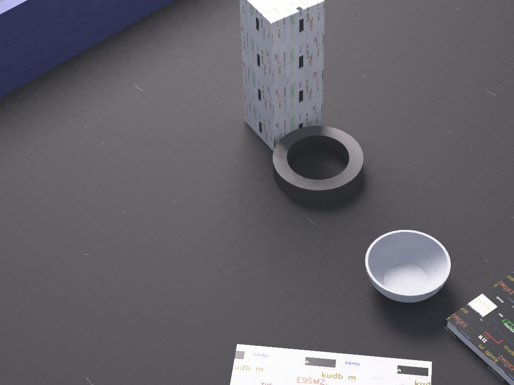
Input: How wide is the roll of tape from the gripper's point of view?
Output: 0.4 feet
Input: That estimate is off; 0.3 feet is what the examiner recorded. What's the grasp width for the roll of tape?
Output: 0.3 feet
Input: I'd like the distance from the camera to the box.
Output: 3.9 feet
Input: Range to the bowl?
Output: 3.8 feet
